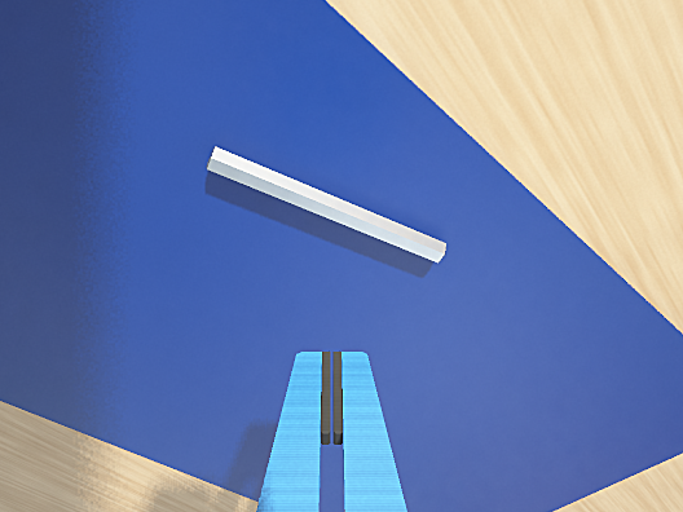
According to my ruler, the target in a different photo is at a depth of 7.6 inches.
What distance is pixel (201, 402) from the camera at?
9 inches.

